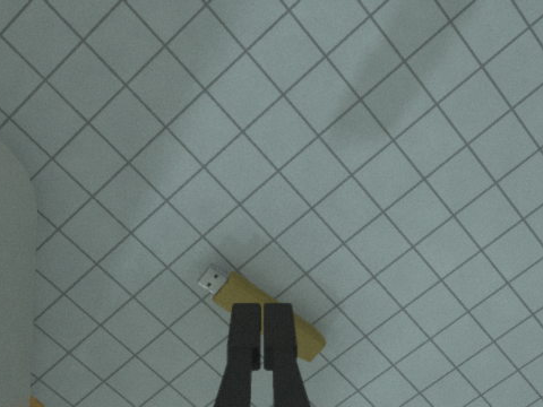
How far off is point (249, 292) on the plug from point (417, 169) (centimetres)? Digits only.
6.3
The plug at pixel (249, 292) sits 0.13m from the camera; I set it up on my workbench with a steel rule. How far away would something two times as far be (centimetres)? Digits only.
26
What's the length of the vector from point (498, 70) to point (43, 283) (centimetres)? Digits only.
14.7
